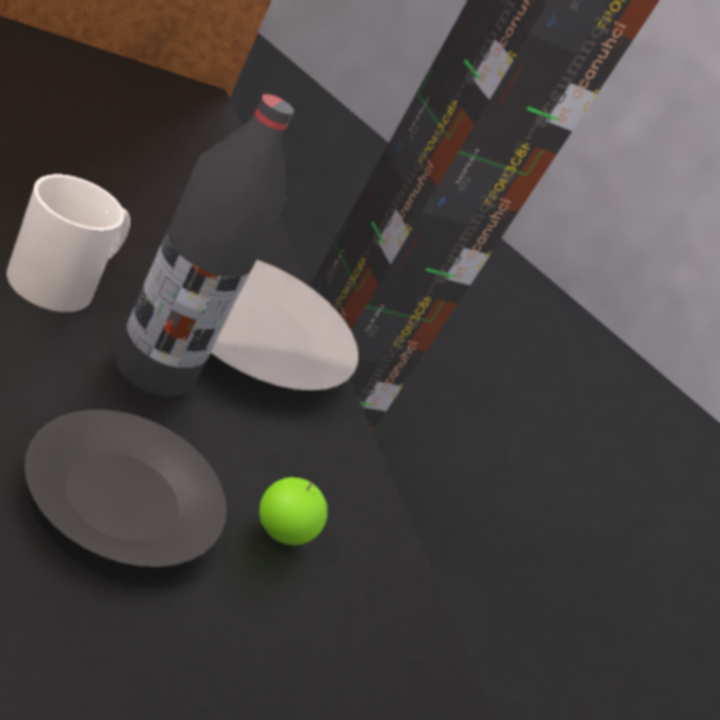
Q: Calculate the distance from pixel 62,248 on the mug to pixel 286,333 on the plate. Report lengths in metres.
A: About 0.307 m.
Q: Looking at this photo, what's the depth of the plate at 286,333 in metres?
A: About 1.194 m.
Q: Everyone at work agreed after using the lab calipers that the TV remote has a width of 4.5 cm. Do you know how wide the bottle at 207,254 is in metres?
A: About 0.084 m.
